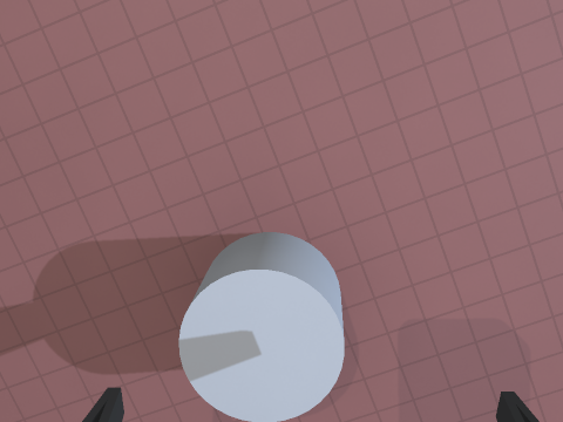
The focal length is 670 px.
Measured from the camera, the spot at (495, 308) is 25cm away.
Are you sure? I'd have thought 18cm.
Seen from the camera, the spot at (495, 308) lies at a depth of 25cm.
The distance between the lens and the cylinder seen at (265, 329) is 21cm.
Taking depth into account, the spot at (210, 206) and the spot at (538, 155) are 12cm apart.
